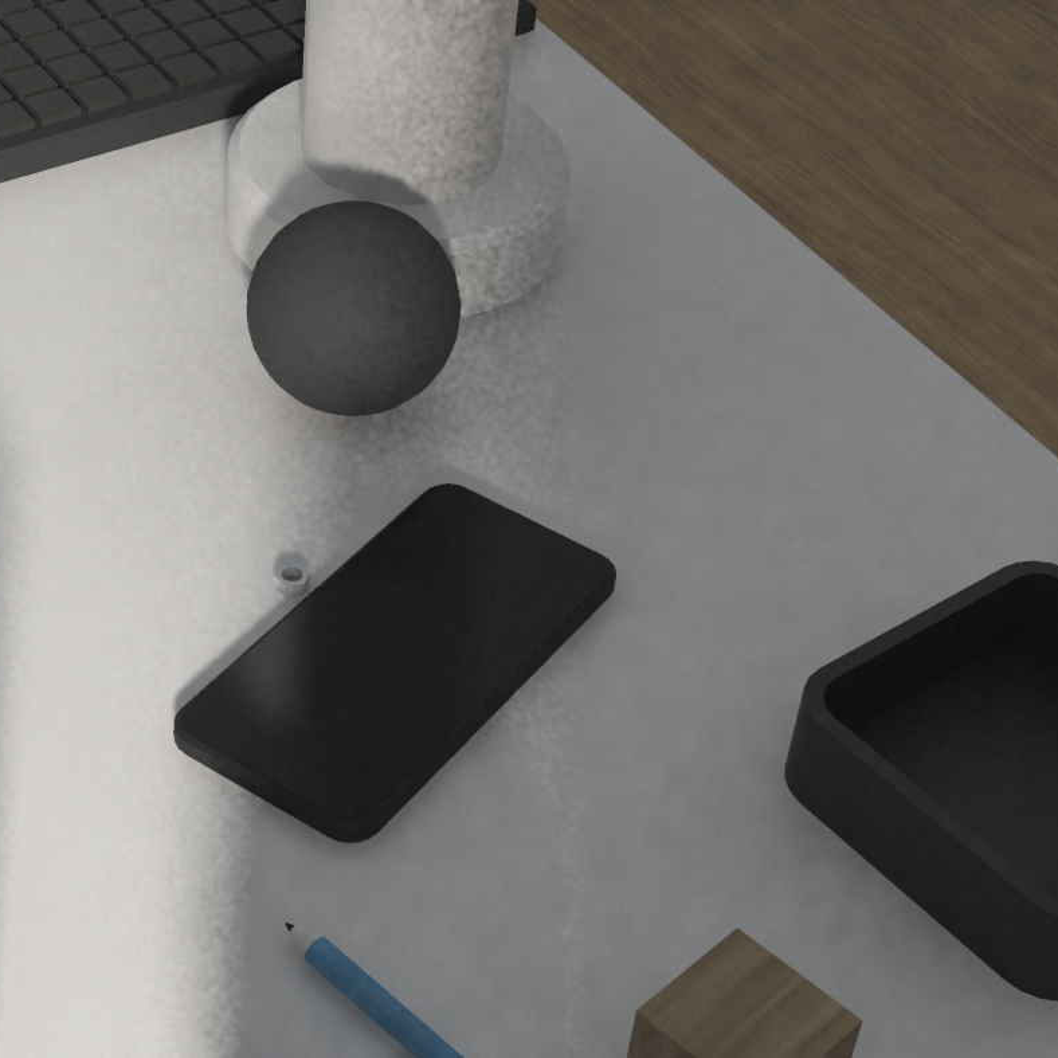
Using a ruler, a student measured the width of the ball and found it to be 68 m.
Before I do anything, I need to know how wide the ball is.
68 m can't be right. It looks like about 68 mm.
